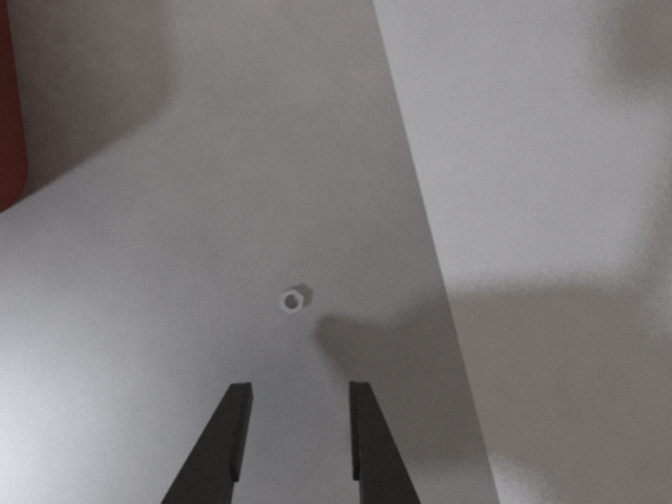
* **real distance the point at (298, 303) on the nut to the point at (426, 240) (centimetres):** 7
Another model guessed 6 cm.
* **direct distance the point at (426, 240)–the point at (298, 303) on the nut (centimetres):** 7
